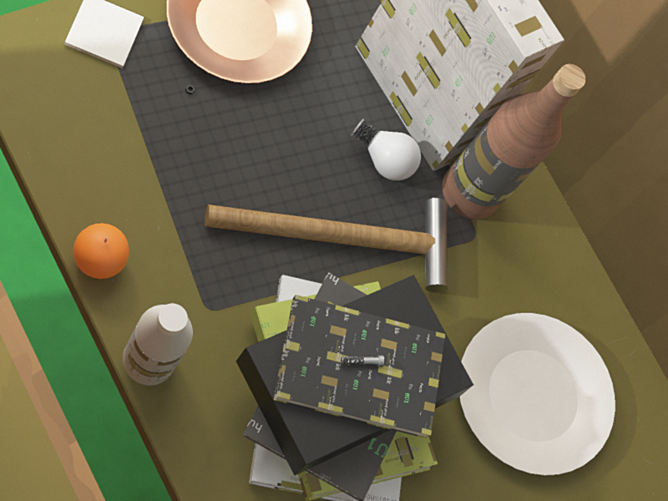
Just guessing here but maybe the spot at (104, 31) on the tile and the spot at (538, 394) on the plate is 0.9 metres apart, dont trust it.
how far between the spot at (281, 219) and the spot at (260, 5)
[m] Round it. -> About 0.3 metres
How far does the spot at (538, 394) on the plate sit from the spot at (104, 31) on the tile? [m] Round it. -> About 0.7 metres
